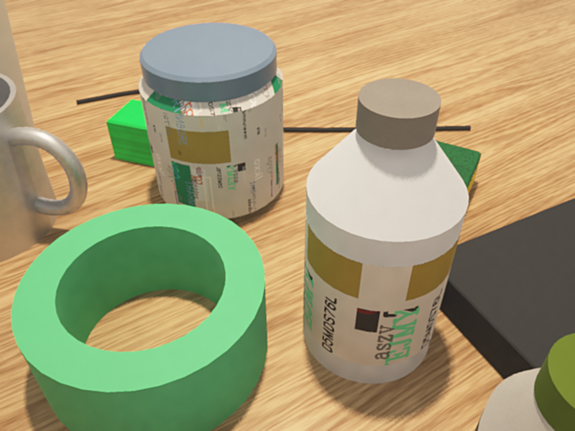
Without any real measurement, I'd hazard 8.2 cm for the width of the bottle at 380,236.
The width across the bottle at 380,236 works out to 6.2 cm.
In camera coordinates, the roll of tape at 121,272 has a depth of 28.8 cm.
